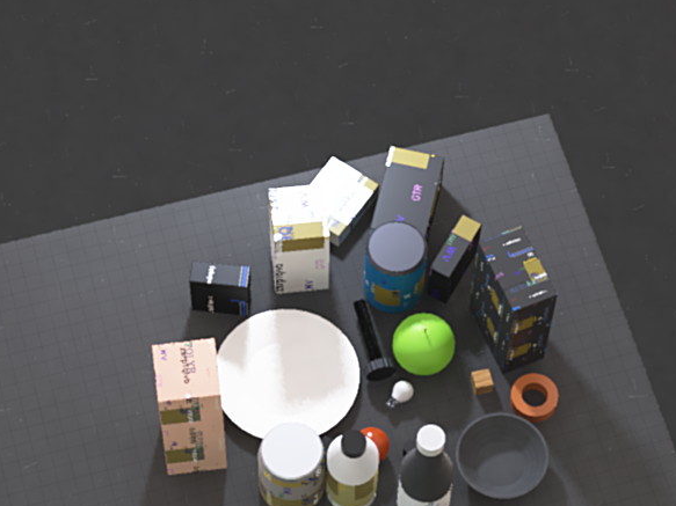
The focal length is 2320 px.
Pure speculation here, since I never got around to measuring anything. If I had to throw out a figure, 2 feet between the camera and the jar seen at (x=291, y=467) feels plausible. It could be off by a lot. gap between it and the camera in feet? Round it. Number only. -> 9
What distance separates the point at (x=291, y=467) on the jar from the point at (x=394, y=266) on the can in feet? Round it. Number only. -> 1
